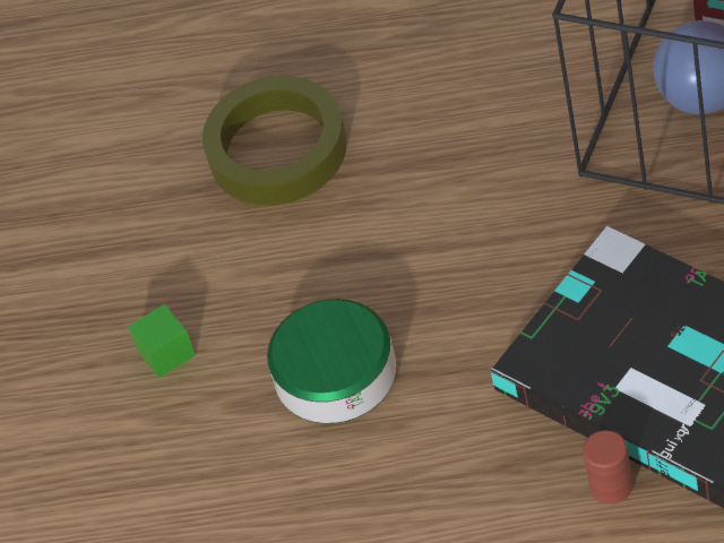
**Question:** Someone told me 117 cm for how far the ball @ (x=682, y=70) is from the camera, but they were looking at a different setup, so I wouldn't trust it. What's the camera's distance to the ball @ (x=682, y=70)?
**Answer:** around 196 cm

